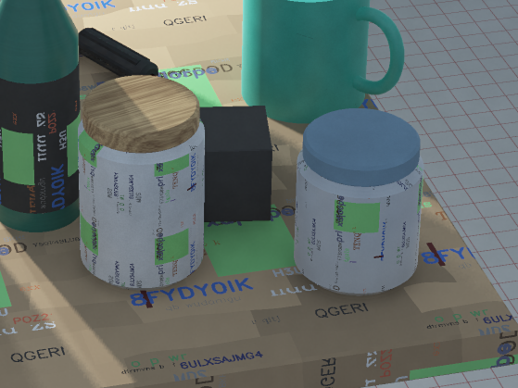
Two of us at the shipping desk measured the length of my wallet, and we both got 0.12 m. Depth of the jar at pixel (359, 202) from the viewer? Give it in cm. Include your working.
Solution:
Actual size ≈ 7.7 cm
Opposite edges: (295, 199), (420, 204)
Size in pixels = sqrt((420 - 295)^2 + (204 - 199)^2) = 125 px
Focal length ≈ 2270 px
Depth = focal length * actual size / size in pixels = 2270 * 7.7 / 125 = 139.8 cm
